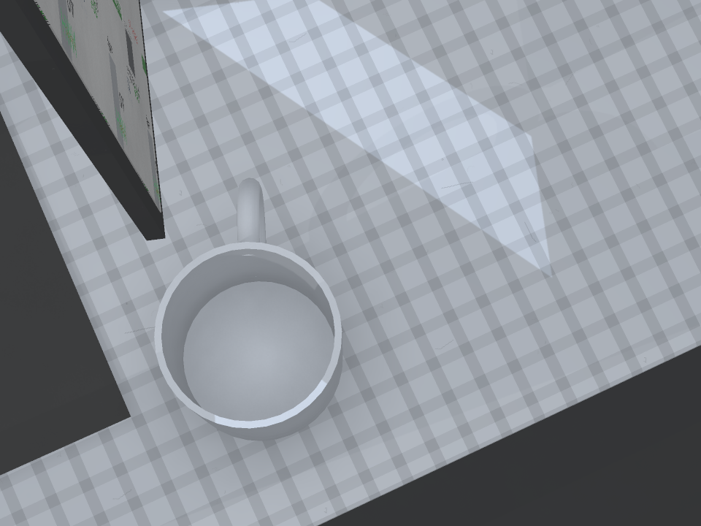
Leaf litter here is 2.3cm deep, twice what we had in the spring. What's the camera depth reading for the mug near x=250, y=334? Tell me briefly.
Maybe 76.8cm.
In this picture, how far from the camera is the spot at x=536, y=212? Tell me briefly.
Around 78.2cm.
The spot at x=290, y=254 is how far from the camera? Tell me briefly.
About 68.3cm.
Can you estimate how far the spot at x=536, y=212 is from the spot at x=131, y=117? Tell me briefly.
Somewhere around 26.1cm.
